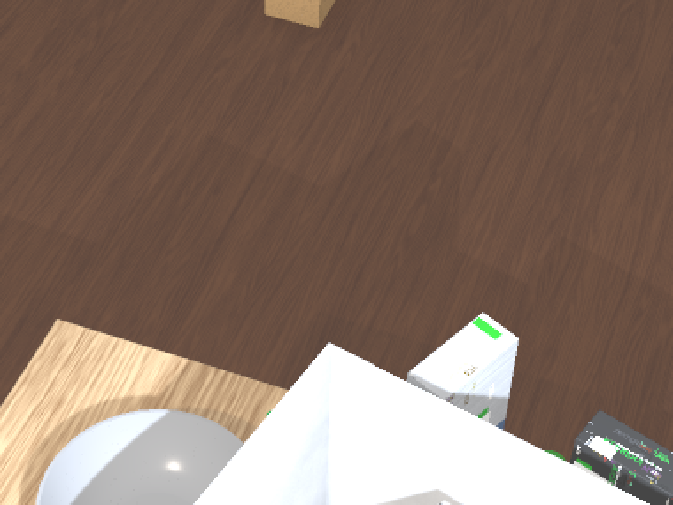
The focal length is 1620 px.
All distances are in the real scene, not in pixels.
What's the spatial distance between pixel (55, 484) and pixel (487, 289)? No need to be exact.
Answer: I'd say 133 centimeters.
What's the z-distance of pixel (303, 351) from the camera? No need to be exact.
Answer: Roughly 251 centimeters from the viewpoint.
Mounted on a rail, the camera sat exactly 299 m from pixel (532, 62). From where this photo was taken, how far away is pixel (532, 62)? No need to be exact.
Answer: 299 m can't be right. It looks like about 299 centimeters.
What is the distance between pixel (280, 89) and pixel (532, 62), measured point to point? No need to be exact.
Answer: About 47 centimeters, straight-line.
